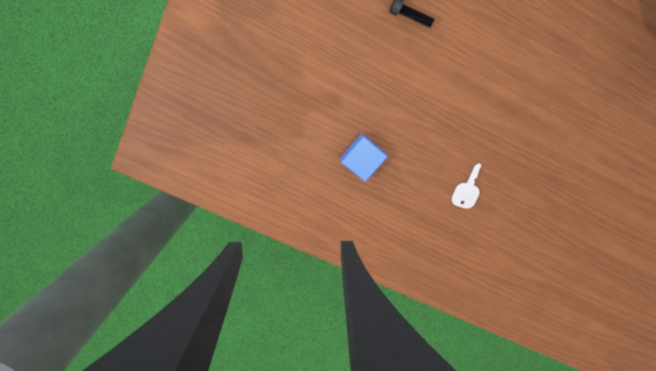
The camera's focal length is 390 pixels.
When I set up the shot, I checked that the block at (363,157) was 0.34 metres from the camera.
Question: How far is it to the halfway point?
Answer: 0.17 metres.

